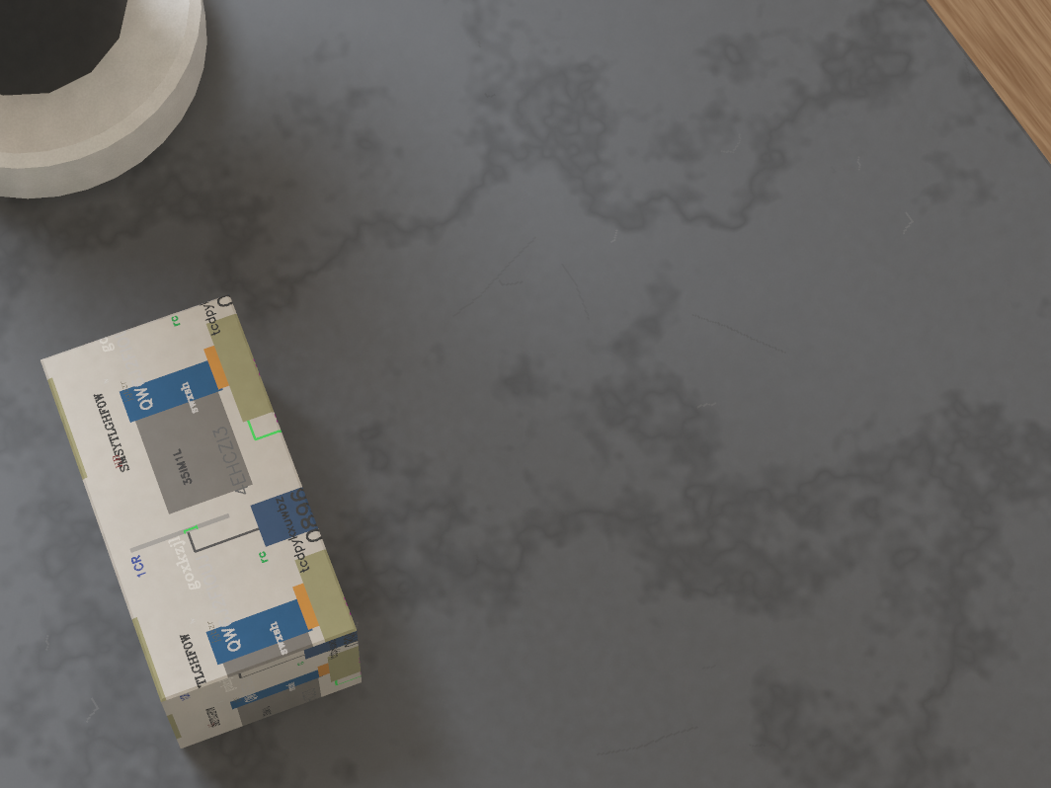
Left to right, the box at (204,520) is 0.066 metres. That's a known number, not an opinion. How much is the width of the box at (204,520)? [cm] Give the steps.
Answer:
Real size ≈ 6.6 cm (as stated)
So the width is 6.6 cm.
